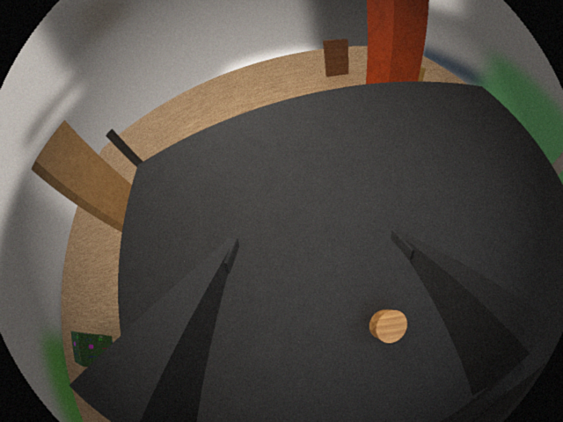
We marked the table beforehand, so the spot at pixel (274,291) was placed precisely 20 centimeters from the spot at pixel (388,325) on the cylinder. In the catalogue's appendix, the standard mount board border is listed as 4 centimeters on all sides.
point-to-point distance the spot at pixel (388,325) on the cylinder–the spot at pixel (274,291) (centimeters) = 20
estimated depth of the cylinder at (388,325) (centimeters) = 22
